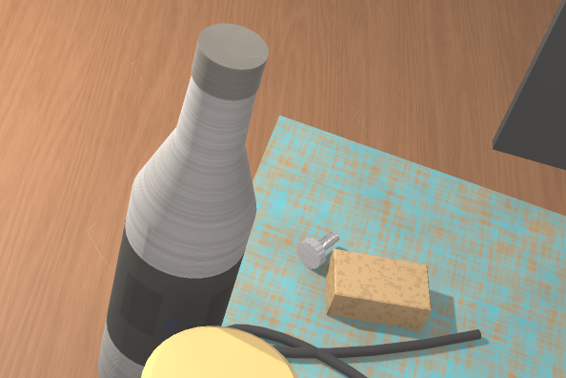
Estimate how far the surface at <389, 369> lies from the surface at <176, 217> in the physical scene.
8.5 inches.
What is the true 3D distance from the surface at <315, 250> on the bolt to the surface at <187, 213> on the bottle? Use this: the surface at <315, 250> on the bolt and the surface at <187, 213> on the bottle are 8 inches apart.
8 inches.
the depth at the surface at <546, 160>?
26.1 inches.
